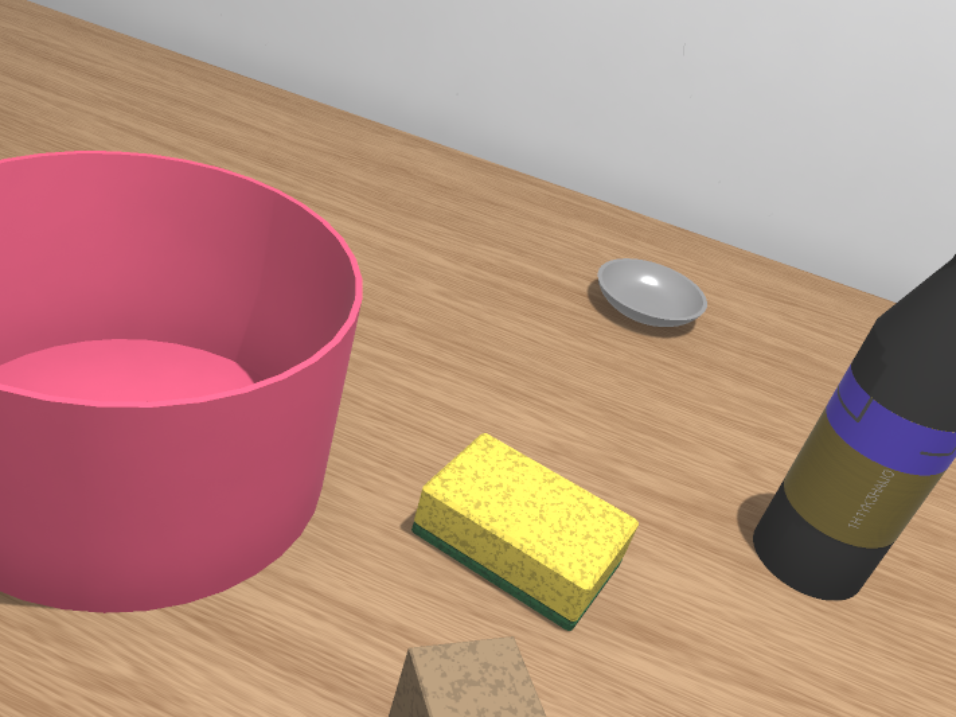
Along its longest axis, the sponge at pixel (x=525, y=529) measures 9.3 centimetres.
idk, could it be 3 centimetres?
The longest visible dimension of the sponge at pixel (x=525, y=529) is 9.3 centimetres.
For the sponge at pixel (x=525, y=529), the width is 6.3 centimetres.
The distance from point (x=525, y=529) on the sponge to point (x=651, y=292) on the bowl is 31.9 centimetres.
